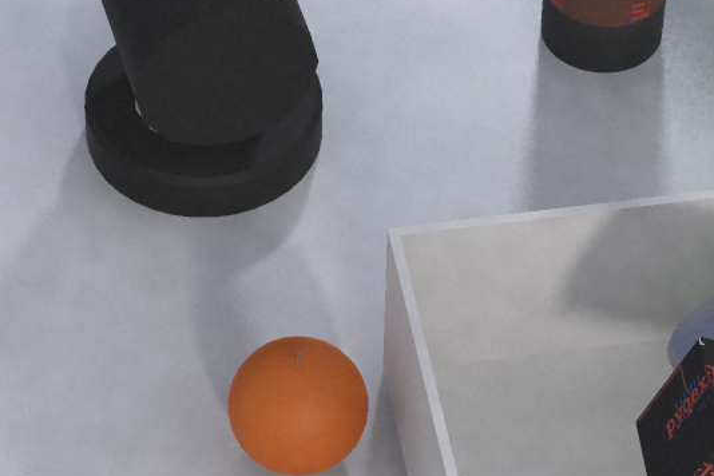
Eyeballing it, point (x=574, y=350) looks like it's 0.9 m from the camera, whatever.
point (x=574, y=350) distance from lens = 2 m
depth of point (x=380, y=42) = 2.2 m
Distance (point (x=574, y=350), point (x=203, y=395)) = 0.2 m
